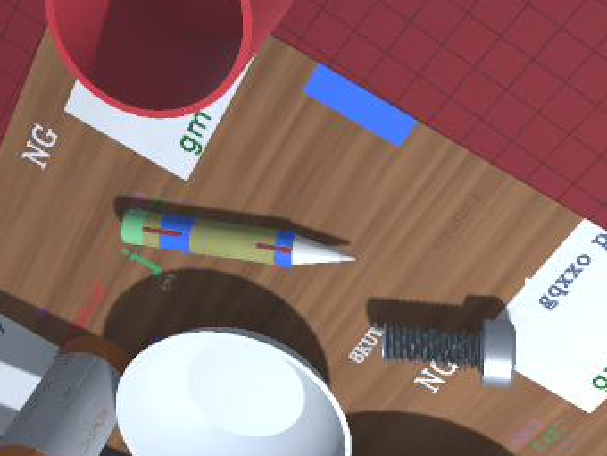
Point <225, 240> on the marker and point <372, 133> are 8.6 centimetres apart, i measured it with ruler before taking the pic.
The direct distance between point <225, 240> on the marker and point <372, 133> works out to 8.6 centimetres.
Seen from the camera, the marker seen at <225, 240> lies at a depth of 38.5 centimetres.
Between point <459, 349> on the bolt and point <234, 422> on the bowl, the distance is 14.1 centimetres.
